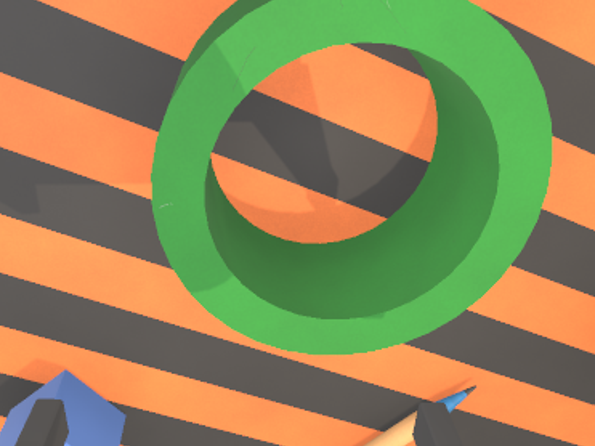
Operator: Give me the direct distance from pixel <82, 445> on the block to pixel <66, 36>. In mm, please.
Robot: 143 millimetres
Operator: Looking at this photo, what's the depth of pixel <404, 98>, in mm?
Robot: 186 millimetres
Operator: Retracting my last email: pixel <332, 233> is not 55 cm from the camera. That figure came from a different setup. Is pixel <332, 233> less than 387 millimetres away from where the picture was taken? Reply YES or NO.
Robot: YES
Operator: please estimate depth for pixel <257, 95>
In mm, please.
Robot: 180 millimetres
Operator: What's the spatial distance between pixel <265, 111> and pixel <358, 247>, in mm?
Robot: 57 millimetres
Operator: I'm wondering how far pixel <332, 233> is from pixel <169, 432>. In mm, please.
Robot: 118 millimetres
